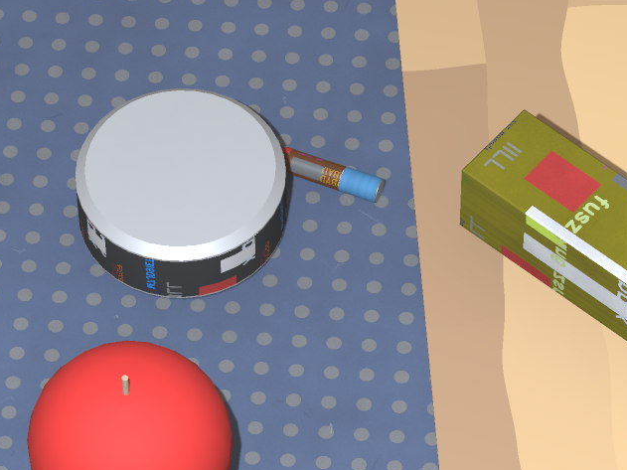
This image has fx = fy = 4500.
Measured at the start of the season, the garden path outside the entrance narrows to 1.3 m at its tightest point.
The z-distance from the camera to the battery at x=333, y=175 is 1.84 m.
